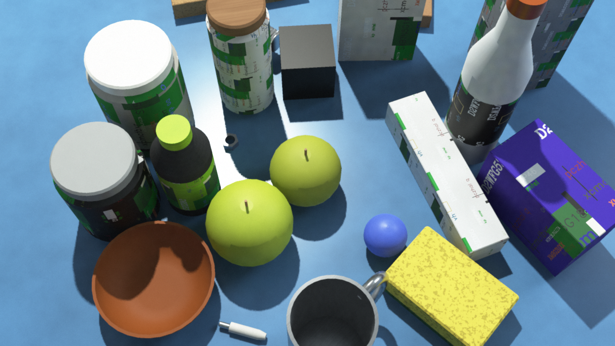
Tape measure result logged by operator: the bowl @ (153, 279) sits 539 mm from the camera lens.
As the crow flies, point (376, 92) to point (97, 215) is 282 mm.
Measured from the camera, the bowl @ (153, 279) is 539 mm away.
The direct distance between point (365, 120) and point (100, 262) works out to 266 mm.
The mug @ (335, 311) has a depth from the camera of 513 mm.
